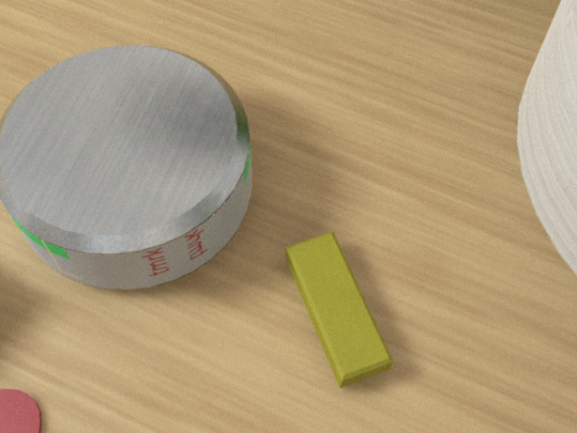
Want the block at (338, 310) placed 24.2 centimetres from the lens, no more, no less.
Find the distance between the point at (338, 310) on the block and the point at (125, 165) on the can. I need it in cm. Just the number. 8.2
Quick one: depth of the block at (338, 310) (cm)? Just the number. 22
